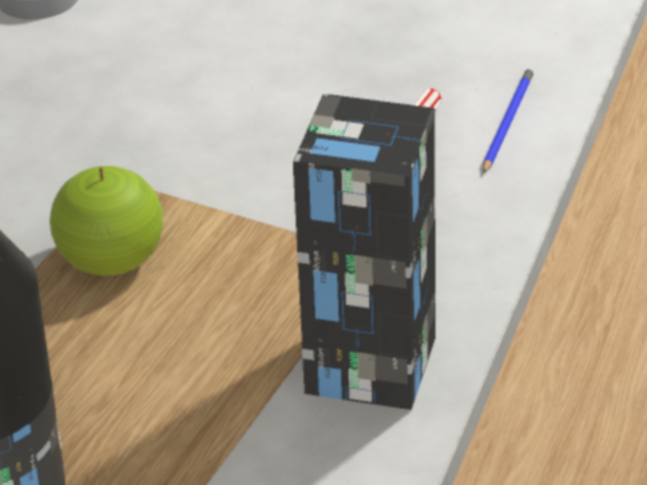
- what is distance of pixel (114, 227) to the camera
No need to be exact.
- 1.7 m
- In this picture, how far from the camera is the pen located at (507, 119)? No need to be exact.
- 1.8 m
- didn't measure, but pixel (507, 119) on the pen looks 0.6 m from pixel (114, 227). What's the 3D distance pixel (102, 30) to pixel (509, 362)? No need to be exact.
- 0.9 m
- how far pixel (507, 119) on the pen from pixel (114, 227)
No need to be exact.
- 0.3 m
